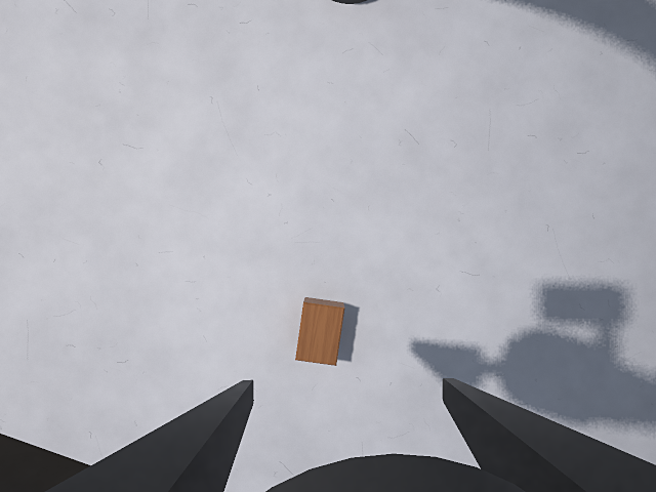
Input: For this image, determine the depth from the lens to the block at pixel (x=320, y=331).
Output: 326 millimetres from the camera.
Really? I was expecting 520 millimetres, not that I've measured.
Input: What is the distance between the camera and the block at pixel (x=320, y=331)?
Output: About 326 millimetres.
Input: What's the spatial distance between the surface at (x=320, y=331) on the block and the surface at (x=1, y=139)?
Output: Looks like 371 millimetres.
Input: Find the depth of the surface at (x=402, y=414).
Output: 359 millimetres or so.
